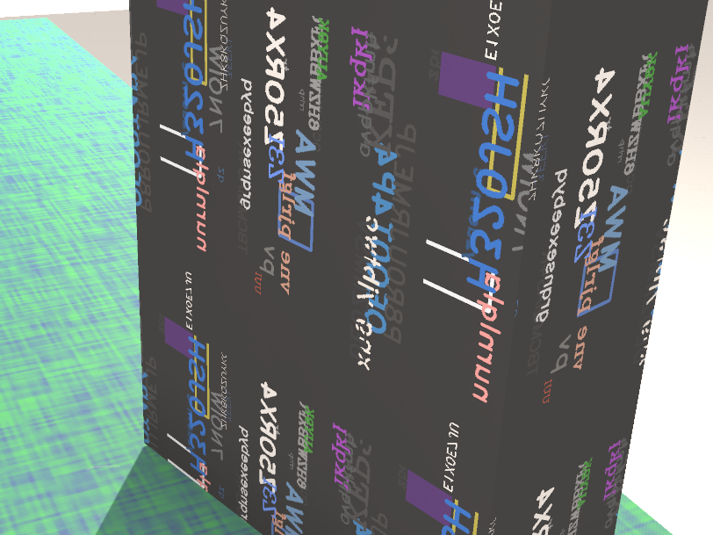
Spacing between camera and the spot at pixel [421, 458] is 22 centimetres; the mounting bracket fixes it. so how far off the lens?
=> 22 centimetres
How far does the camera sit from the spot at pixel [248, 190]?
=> approximately 23.9 centimetres
